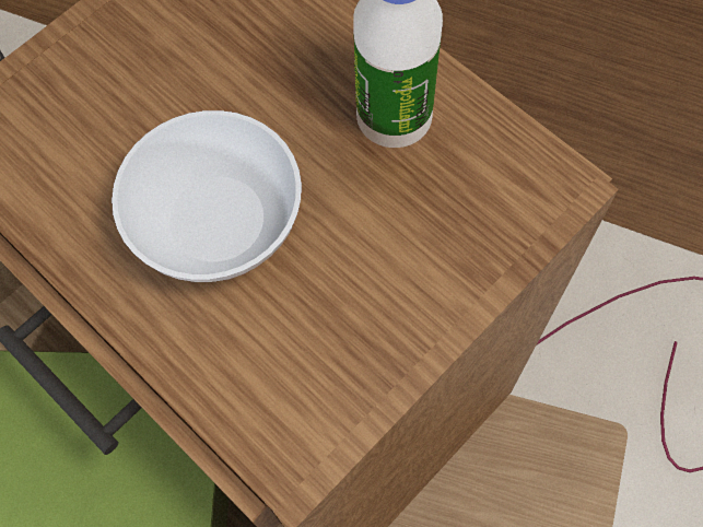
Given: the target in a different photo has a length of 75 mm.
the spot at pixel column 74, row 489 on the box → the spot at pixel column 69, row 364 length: 89 mm
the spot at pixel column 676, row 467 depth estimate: 984 mm
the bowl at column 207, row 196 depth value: 572 mm
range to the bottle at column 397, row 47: 492 mm
